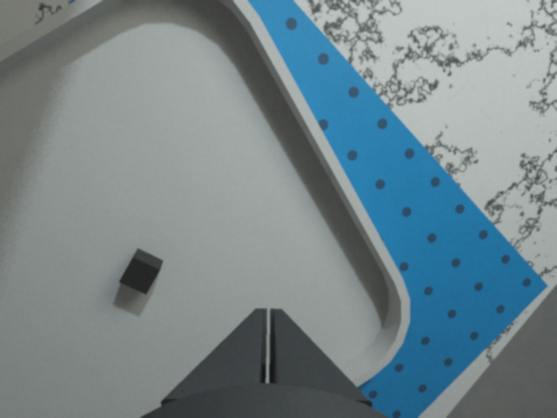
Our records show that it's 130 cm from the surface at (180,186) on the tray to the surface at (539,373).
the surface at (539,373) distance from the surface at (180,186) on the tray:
130 cm
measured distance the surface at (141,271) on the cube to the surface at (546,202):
24.1 cm
